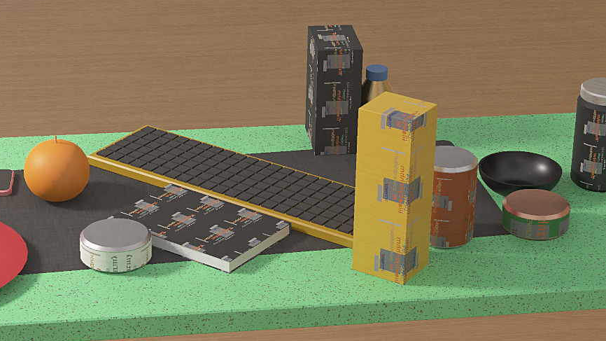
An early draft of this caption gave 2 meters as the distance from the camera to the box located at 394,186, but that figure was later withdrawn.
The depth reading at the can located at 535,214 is 2.2 meters.
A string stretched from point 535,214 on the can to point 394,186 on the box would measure 0.2 meters.
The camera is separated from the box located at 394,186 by 2.1 meters.
